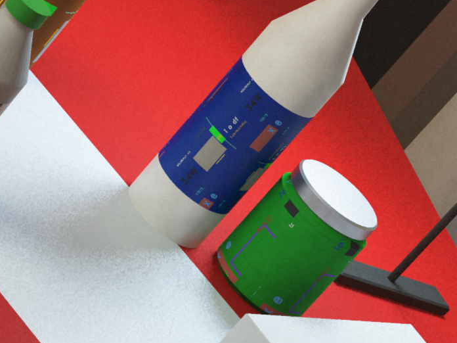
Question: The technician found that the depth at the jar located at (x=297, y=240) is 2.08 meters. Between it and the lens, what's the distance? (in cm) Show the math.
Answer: Depth: about 208.0 cm (from the question)
Answer: 208.0 cm
